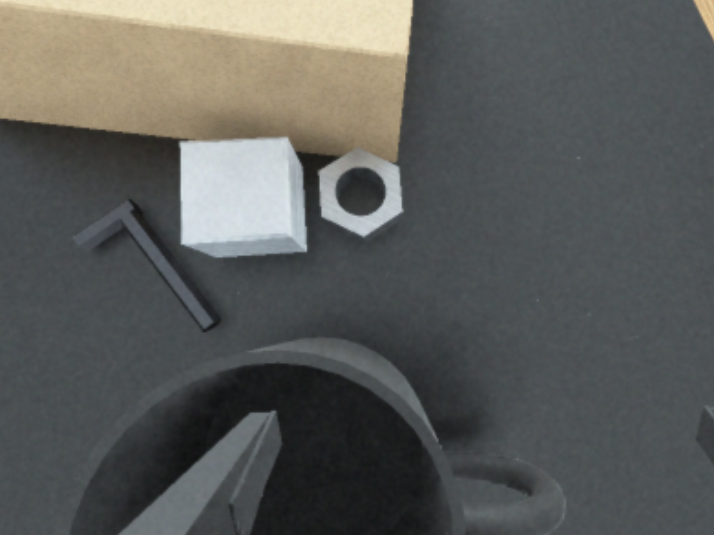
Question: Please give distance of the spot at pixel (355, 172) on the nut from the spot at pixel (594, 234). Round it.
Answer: 11 cm

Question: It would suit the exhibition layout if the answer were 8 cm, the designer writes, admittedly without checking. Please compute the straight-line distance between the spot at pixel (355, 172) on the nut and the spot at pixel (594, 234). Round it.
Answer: 11 cm

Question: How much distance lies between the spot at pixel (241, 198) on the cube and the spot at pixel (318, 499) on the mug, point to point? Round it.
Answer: 12 cm

